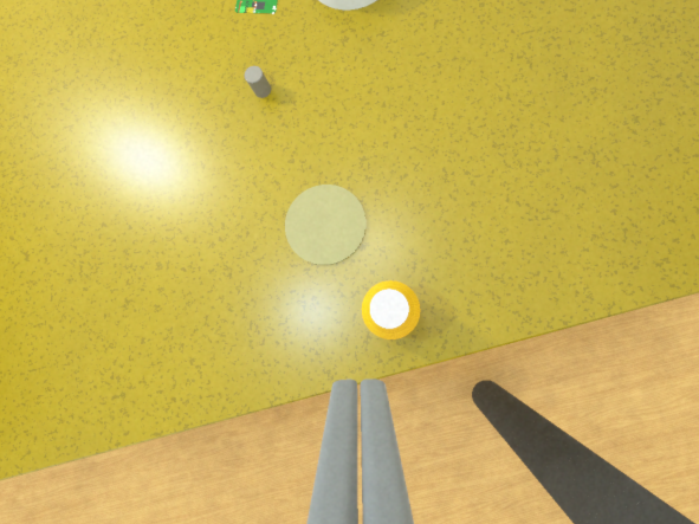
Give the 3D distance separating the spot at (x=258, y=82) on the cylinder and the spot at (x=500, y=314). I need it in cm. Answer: Straight line: 36.9 cm.
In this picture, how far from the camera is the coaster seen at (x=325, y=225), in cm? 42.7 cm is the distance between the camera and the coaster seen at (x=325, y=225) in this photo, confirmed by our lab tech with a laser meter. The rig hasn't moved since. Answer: That's given as 42.7 cm.
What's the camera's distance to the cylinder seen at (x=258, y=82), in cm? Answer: 43.5 cm from the camera.
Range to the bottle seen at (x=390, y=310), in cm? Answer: The camera is 29.7 cm from the bottle seen at (x=390, y=310).
